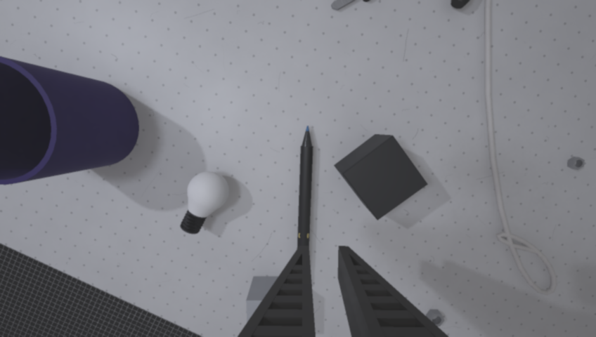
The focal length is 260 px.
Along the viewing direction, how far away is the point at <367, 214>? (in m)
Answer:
0.235 m
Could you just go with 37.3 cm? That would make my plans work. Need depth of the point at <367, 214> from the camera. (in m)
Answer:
0.235 m
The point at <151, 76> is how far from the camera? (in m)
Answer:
0.217 m
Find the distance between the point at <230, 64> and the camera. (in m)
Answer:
0.216 m
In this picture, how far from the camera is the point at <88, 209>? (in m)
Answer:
0.234 m
